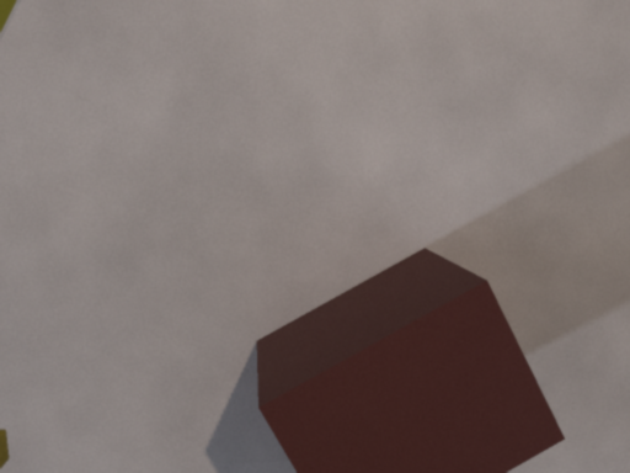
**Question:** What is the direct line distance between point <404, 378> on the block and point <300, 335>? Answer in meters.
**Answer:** about 0.045 meters

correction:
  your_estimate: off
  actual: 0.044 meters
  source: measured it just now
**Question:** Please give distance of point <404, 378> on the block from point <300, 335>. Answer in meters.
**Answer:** 0.044 meters

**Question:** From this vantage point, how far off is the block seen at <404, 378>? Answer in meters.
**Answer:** about 0.155 meters

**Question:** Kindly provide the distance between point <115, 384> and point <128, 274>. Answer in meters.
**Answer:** about 0.04 meters

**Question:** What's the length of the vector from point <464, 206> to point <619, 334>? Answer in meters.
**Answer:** about 0.079 meters

